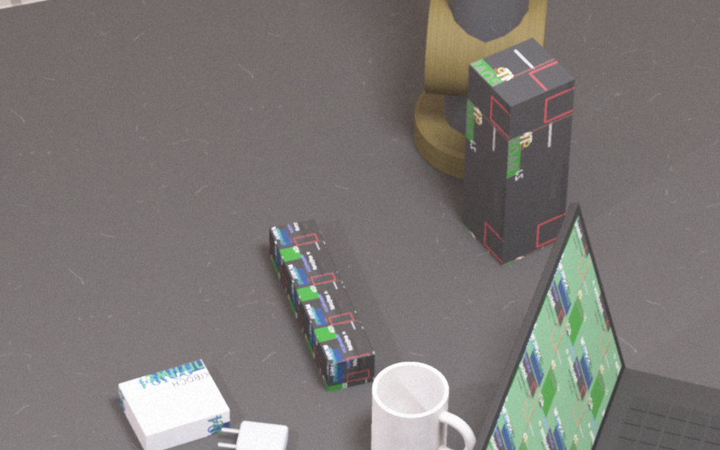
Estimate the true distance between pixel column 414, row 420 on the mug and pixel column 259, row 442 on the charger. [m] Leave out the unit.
0.15
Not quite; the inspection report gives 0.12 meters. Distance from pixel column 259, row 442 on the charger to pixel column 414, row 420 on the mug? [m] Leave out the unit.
0.12
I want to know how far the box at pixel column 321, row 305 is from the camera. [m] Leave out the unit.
2.76
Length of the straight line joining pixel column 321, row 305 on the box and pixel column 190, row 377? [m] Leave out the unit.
0.12
